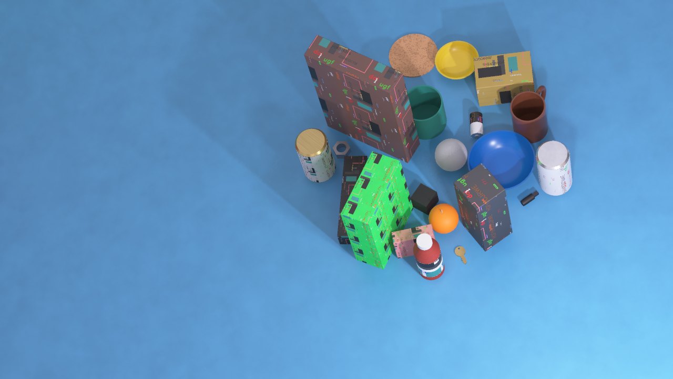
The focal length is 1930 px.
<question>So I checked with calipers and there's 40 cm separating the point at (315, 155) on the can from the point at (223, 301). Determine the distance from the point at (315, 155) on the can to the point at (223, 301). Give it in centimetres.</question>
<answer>40</answer>
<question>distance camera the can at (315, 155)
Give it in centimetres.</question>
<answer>444</answer>
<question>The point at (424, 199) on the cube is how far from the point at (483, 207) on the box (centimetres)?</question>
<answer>25</answer>
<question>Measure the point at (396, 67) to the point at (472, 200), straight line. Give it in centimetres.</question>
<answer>56</answer>
